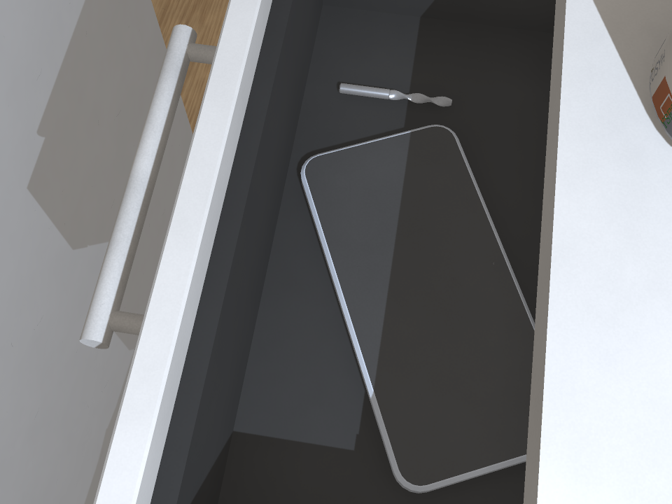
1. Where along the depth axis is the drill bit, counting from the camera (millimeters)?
Looks like 396 mm.
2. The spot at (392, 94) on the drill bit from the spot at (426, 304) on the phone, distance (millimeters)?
Just about 111 mm.
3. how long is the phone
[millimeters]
Estimated 158 mm.
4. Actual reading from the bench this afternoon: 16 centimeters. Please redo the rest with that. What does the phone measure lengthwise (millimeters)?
I'll go with the given 160 mm.
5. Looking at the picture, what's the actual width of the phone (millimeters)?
78 mm wide.
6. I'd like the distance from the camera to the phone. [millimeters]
The depth is 351 mm.
